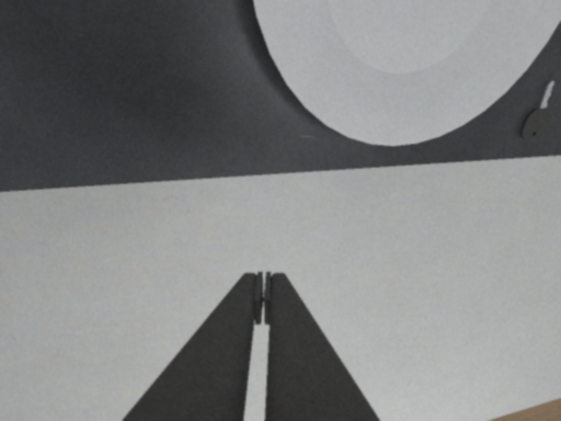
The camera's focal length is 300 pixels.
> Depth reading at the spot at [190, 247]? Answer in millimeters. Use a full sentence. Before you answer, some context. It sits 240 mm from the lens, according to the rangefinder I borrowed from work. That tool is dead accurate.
The camera sees the spot at [190, 247] at a depth of 240 mm.
